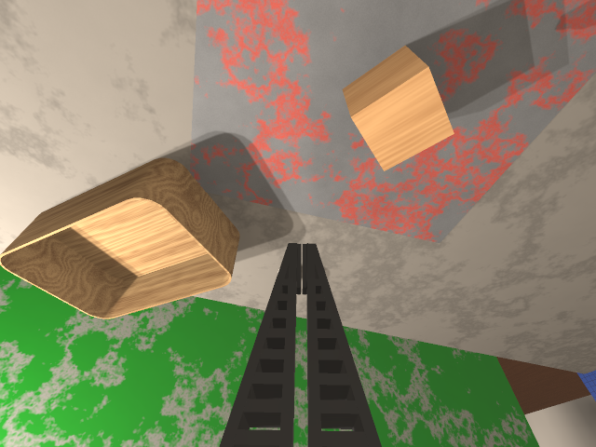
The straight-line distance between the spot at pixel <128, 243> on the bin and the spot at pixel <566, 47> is 16.4 inches.
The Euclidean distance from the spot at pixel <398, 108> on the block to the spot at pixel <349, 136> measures 2.6 inches.
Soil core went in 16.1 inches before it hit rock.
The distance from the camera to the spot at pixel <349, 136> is 9.5 inches.
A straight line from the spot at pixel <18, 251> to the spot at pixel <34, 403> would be 10.6 inches long.
